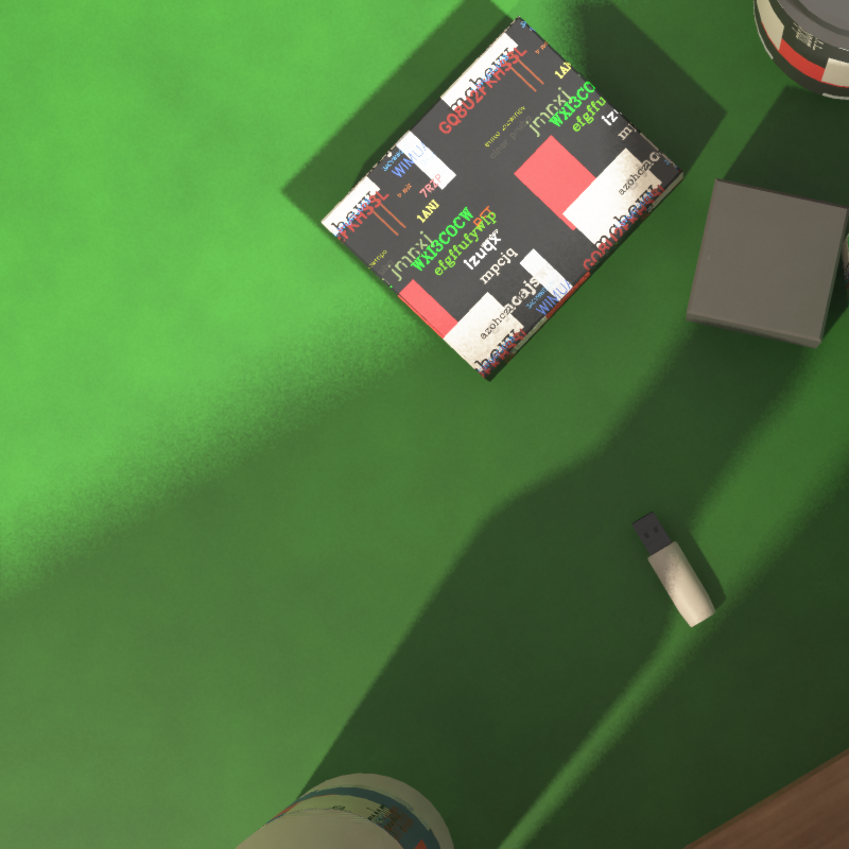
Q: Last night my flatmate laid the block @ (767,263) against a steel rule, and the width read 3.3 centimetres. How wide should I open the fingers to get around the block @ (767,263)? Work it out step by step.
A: Real size = 3.3 cm (as stated)
There's nothing to calculate: the width is 3.3 cm.
